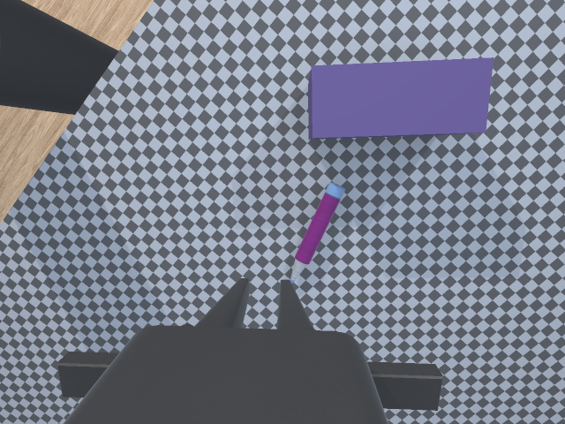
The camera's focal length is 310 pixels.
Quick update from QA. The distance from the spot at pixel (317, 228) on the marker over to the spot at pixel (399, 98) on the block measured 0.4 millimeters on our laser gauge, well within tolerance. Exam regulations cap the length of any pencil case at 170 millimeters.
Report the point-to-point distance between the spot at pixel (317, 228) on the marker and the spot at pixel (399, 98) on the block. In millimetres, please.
Roughly 108 millimeters. The 0.4 millimeters figure must have the wrong number or unit.
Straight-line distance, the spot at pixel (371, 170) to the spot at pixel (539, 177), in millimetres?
128 millimeters.
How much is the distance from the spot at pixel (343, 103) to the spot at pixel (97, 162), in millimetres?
199 millimeters.
